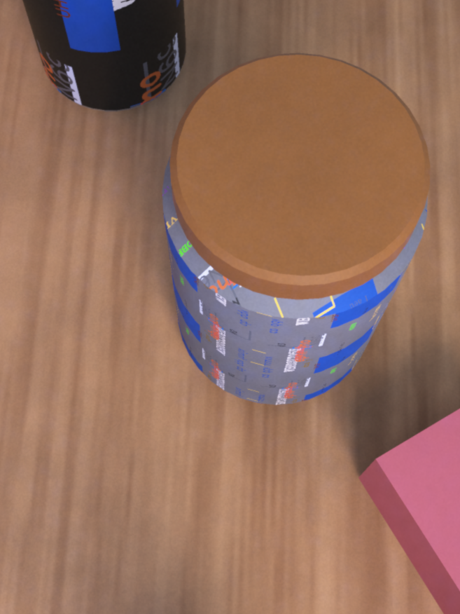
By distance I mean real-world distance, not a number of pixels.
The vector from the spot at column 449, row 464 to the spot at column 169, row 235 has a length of 12.9 cm.
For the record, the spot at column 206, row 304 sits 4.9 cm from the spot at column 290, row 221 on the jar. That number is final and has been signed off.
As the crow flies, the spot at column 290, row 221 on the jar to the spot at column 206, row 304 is 4.9 cm.
